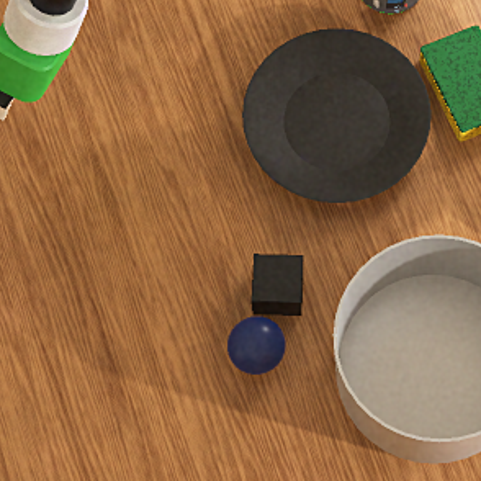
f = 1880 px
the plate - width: 0.6ft
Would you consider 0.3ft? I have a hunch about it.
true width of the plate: 0.6ft
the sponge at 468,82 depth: 6.4ft
